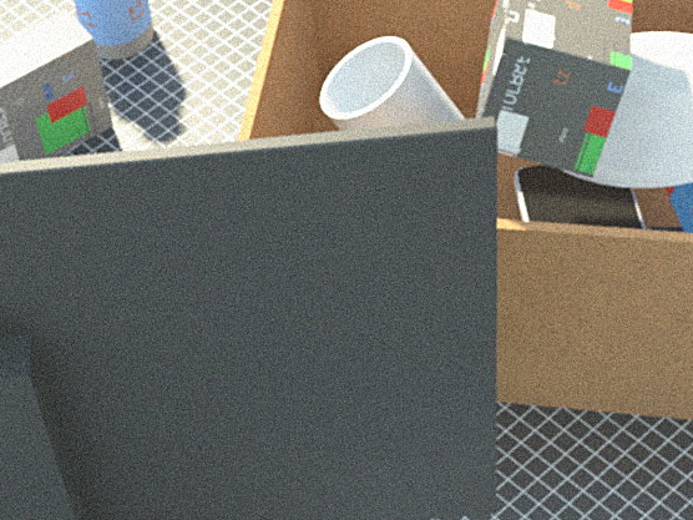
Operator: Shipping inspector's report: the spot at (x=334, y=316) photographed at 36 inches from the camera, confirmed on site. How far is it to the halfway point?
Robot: That comes to 18 inches.
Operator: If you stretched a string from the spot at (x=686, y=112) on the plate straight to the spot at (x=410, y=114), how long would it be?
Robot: I get 6.7 inches.
